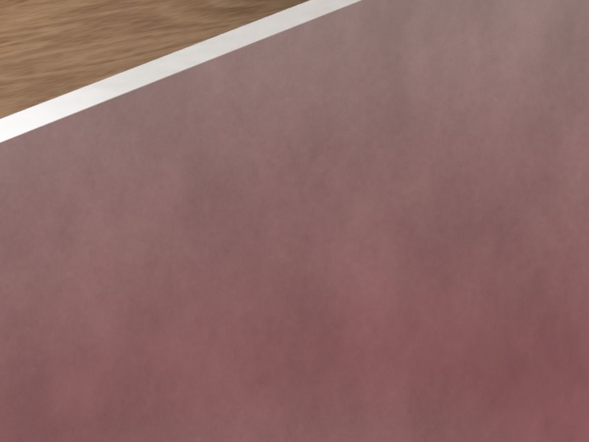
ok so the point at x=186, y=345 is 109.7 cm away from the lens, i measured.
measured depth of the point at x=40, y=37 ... 177.2 cm
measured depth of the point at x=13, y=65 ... 176.6 cm
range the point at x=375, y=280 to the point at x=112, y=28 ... 63.4 cm
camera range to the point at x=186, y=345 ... 109.7 cm
